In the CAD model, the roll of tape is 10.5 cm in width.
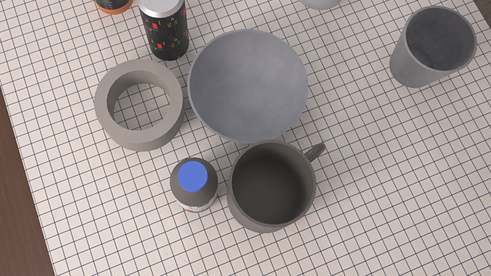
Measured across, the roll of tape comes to 10.5 cm.
